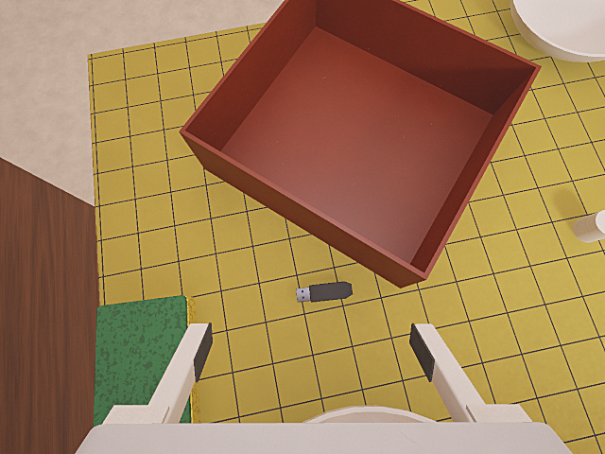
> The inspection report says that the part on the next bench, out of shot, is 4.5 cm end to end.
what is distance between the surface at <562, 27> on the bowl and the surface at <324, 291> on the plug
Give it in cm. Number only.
39.3
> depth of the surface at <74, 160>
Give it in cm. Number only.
124.6
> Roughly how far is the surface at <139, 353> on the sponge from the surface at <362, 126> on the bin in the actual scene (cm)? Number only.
29.1
